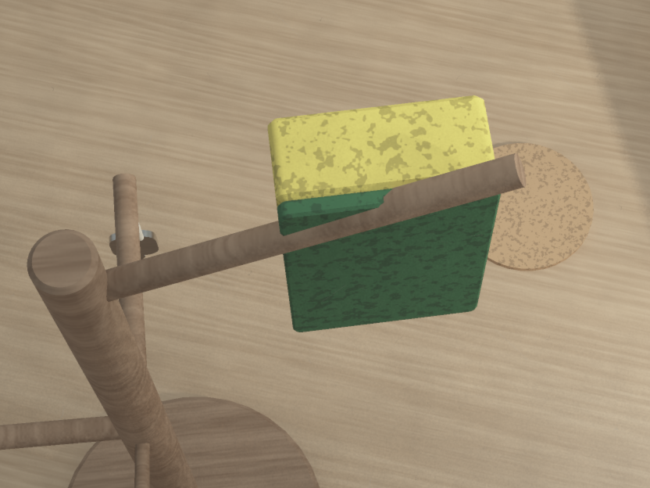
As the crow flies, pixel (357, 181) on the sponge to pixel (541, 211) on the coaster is 49.1 cm.
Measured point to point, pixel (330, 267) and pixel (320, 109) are 48.2 cm apart.
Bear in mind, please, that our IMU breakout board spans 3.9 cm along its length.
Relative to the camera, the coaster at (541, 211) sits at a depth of 92.5 cm.
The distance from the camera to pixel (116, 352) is 52.5 cm.
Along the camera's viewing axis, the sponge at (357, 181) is 45.2 cm out.
